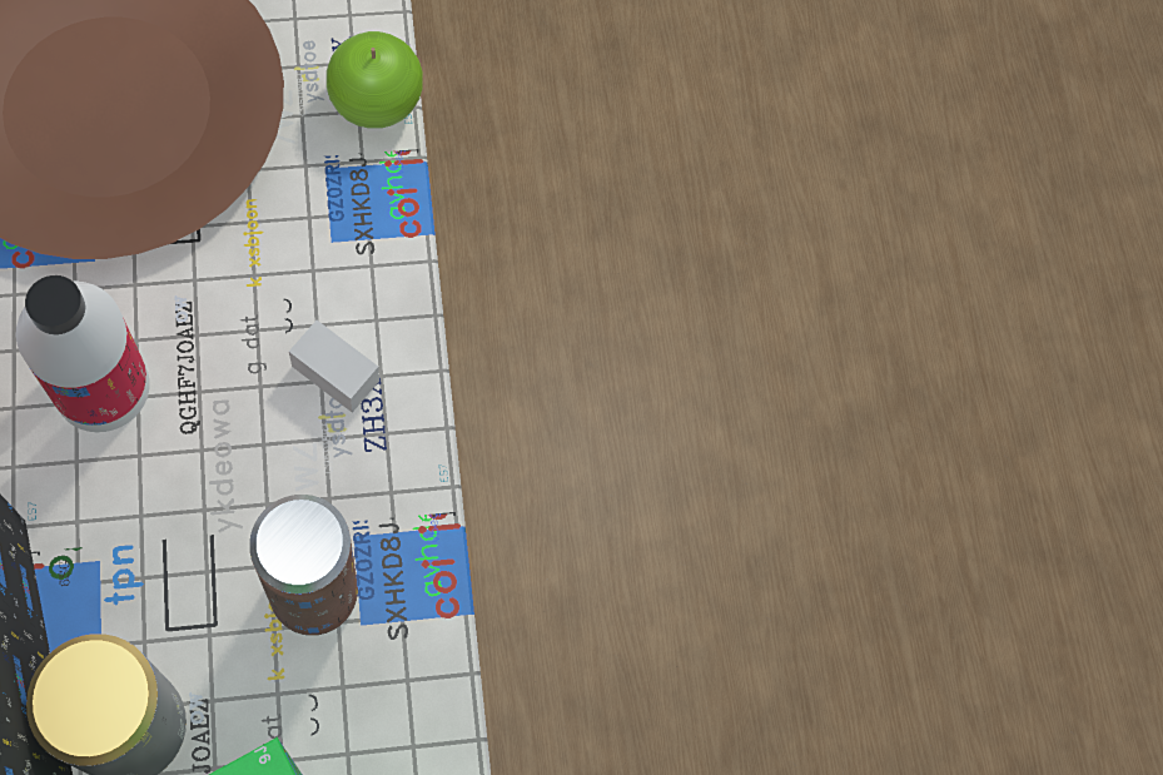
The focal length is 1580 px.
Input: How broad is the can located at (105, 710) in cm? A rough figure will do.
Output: Around 6 centimetres
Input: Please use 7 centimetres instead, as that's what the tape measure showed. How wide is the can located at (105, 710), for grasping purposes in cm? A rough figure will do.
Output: 7 centimetres
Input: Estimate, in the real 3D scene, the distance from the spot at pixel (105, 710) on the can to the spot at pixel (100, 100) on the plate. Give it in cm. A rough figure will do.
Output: Around 48 centimetres
